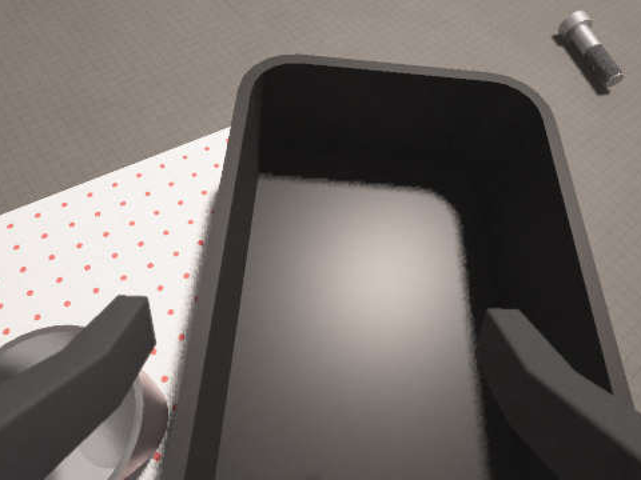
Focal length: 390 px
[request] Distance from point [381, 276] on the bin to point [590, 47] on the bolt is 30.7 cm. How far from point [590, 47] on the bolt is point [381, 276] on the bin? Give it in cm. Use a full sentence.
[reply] The distance from point [381, 276] on the bin to point [590, 47] on the bolt is 30.7 cm.
